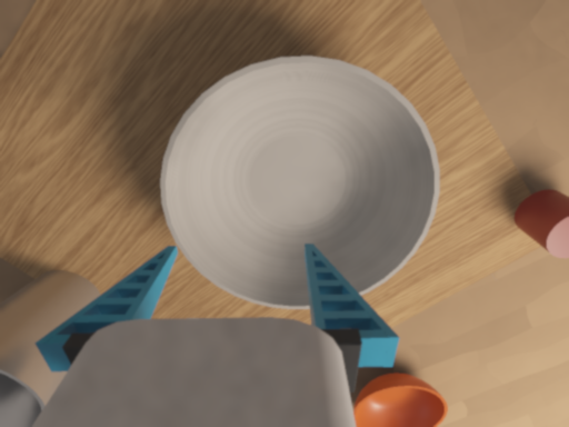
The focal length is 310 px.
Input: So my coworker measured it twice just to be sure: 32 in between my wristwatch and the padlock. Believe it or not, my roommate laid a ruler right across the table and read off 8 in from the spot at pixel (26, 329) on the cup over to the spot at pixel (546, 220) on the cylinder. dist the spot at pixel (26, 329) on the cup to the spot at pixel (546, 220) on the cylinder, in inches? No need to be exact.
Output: 8 in, going by the figure you gave.
